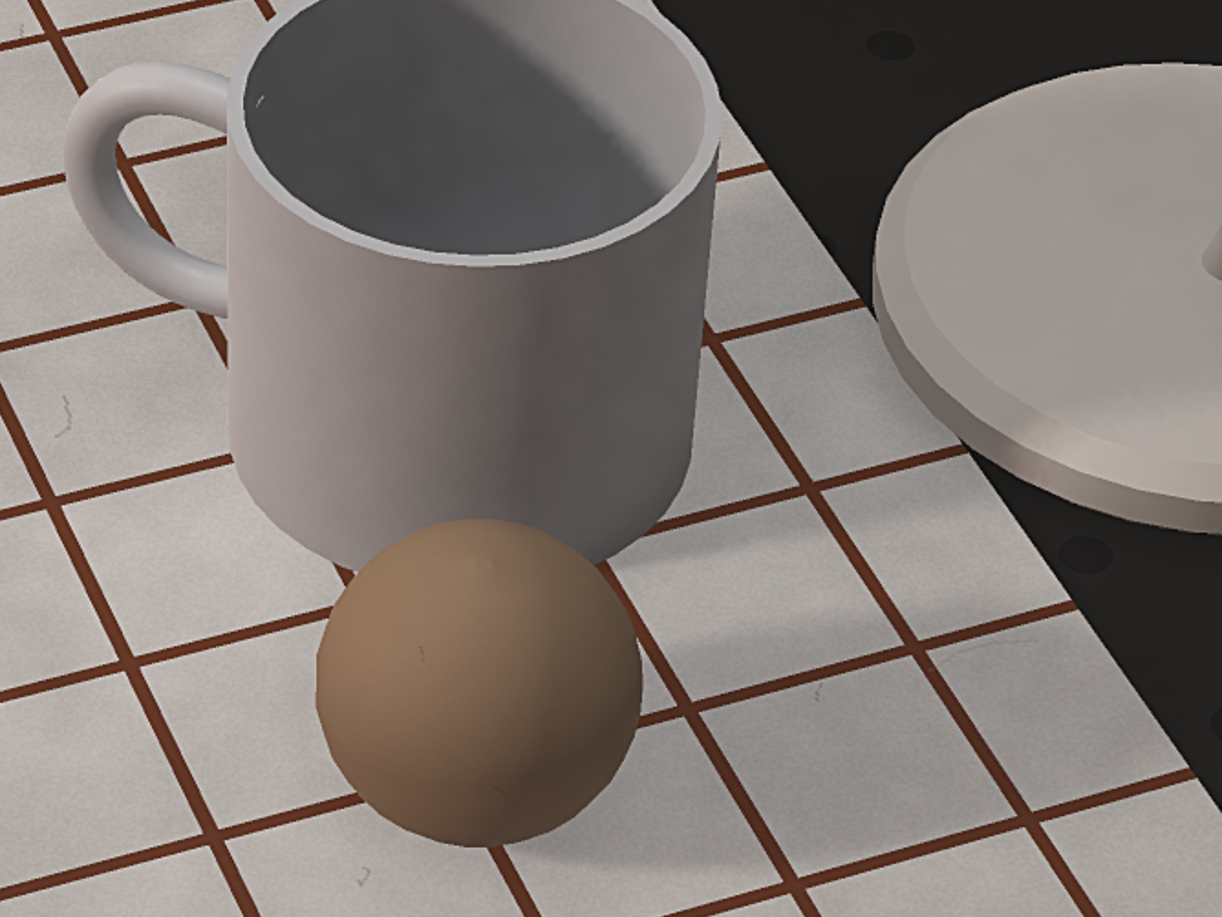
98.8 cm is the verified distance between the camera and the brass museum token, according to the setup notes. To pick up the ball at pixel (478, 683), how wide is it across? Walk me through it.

Depth ≈ 77.5 cm
Edges: (317, 682), (643, 682)
Size in the image = 643 - 317 = 326 px
Focal length ≈ 4550 px
True size = depth * size in the image / focal length = 77.5 * 326 / 4550 = 5.6 cm
